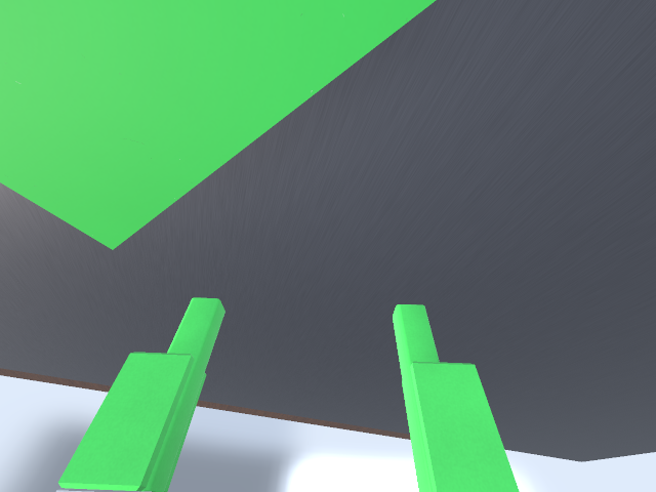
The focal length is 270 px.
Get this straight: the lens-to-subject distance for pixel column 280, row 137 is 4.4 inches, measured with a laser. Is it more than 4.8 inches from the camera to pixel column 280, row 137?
No.
